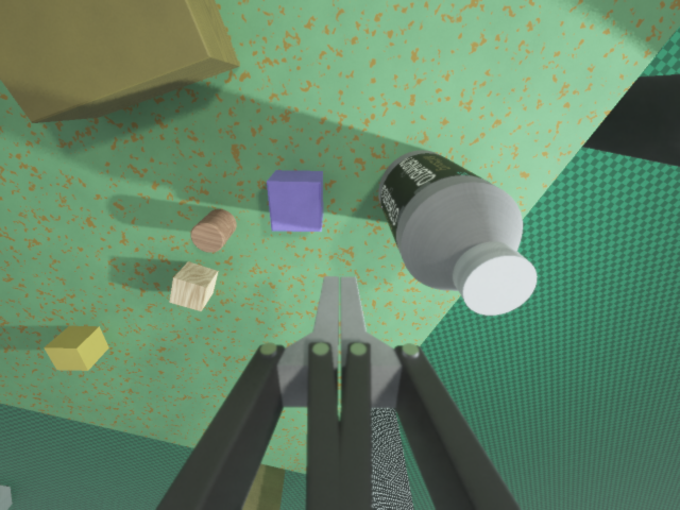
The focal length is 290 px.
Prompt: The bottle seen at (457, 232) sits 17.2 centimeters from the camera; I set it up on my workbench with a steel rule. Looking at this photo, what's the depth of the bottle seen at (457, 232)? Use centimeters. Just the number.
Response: 17.2

